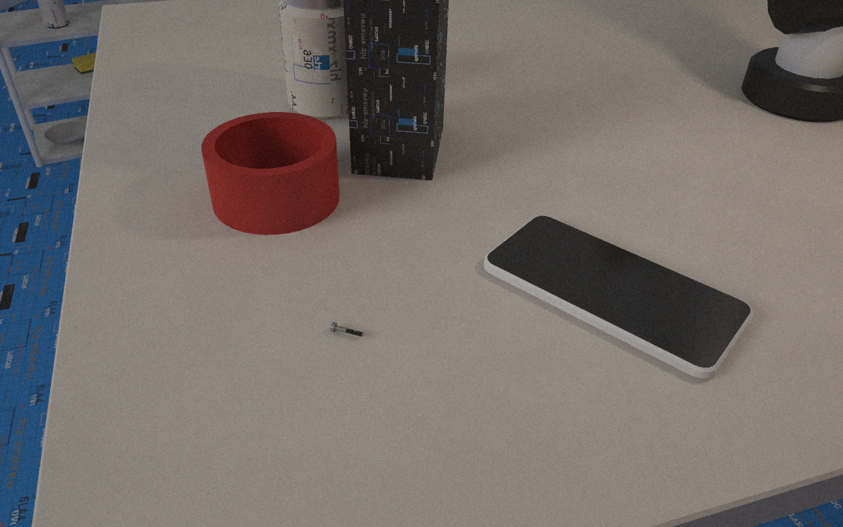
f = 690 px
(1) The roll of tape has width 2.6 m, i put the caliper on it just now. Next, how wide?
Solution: It looks closer to 0.09 m, so I'd double-check that 2.6 m.
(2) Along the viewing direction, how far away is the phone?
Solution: About 0.428 m from the camera.
